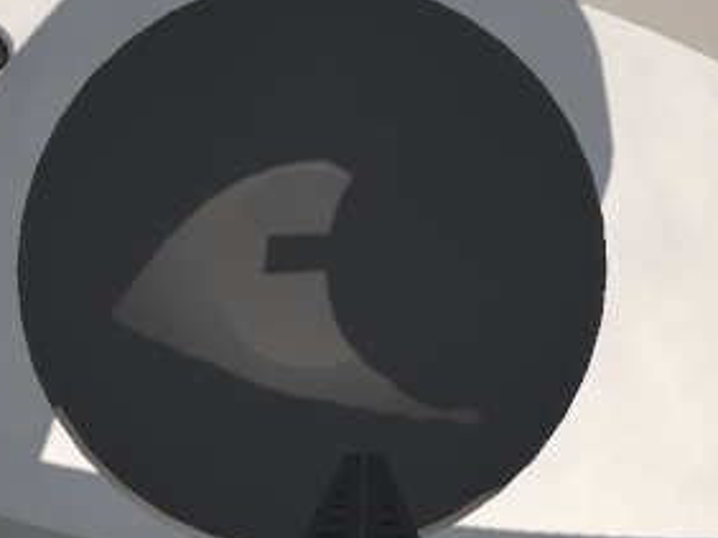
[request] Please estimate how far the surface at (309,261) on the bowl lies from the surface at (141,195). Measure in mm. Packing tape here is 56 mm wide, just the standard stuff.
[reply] Around 63 mm.
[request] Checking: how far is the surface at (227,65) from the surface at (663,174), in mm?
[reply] Around 173 mm.
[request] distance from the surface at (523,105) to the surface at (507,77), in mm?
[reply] Around 10 mm.
